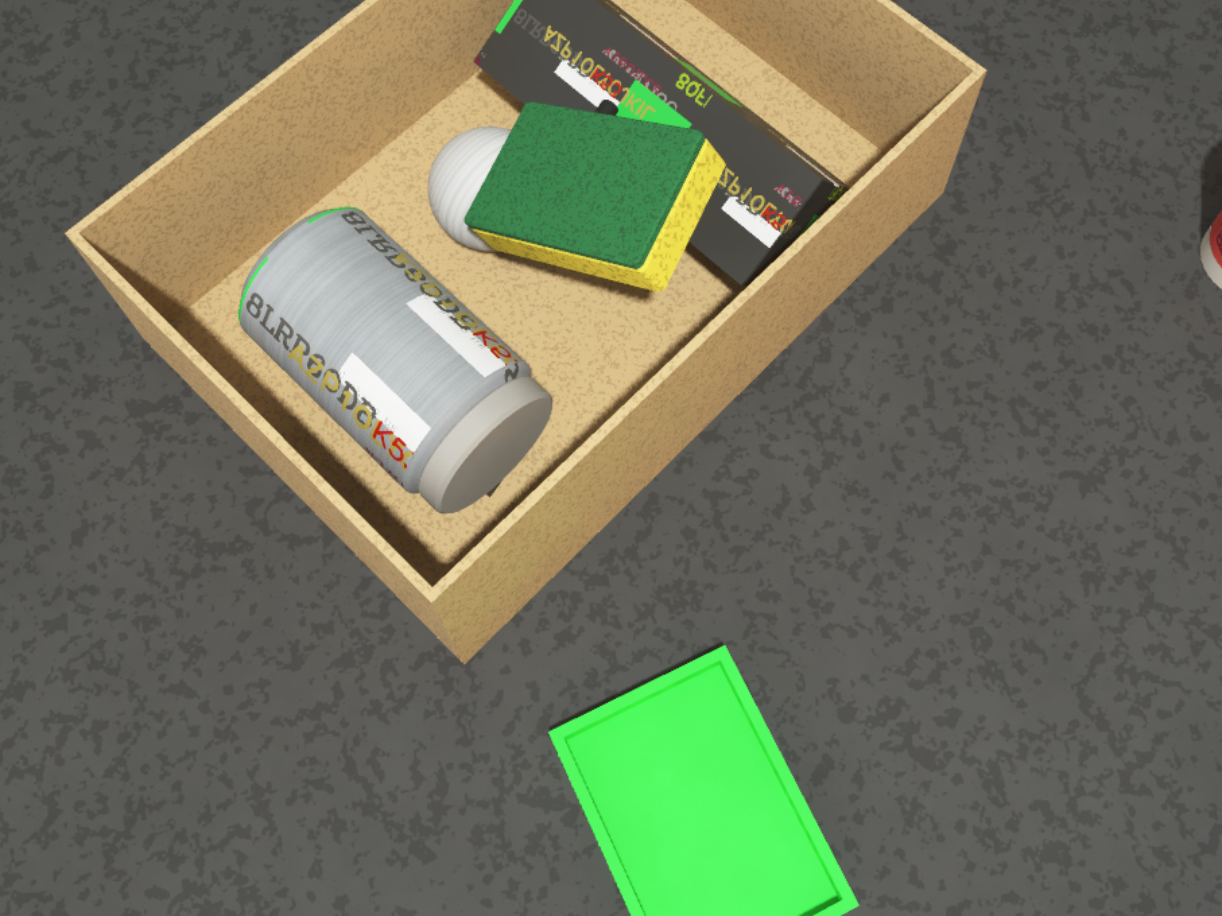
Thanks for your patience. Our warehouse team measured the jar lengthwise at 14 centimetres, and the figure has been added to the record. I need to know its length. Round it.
14 centimetres.

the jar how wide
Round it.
7 centimetres.

